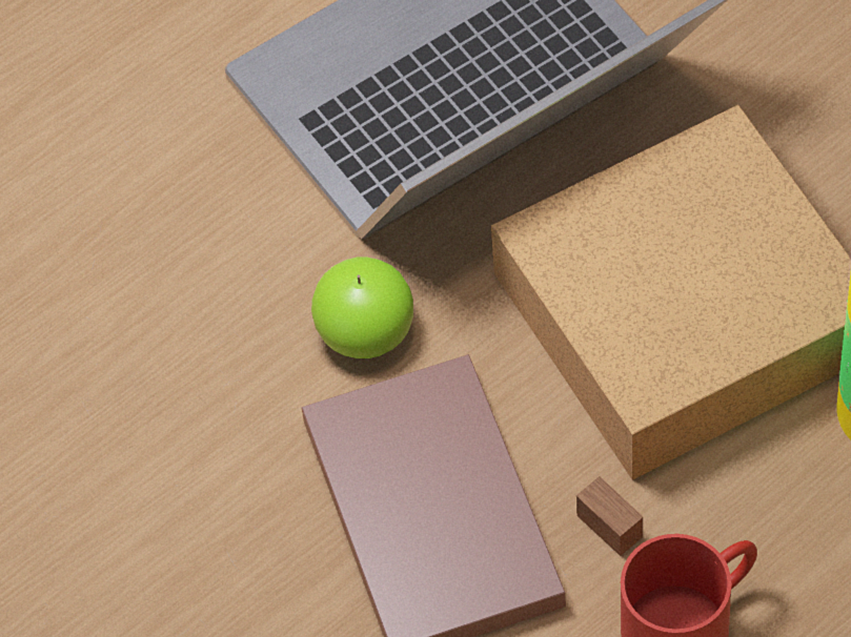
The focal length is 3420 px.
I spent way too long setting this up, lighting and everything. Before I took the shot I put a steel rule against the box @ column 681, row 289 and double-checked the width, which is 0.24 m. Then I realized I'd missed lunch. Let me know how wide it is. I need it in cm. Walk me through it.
Real size ≈ 24.0 cm (from the question)
Answer: 24.0 cm
